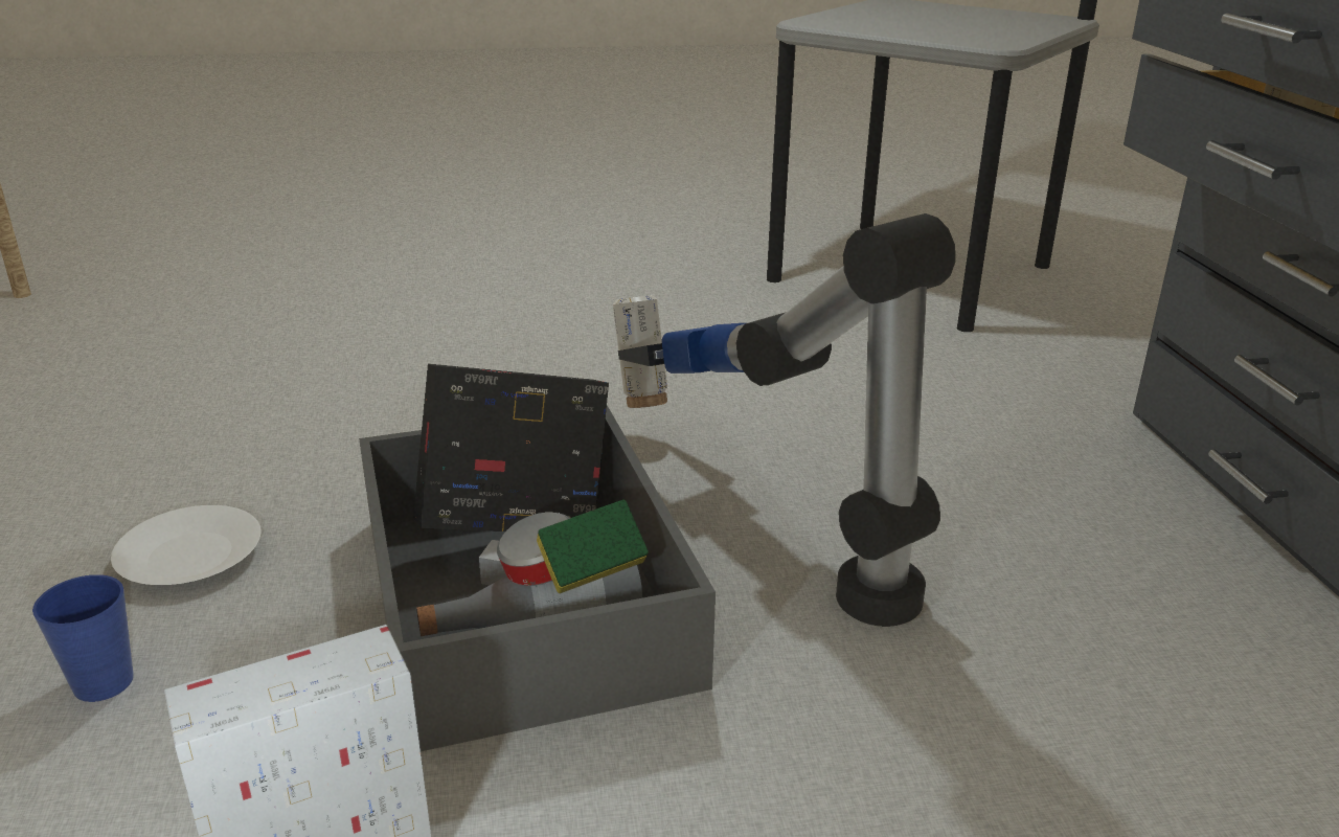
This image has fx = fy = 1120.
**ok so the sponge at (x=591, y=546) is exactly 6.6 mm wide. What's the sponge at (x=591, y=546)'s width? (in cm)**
About 6.6 cm, going by the photo. Is 6.6 mm a typo?

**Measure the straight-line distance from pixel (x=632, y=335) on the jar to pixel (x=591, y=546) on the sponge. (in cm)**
About 44.3 cm.

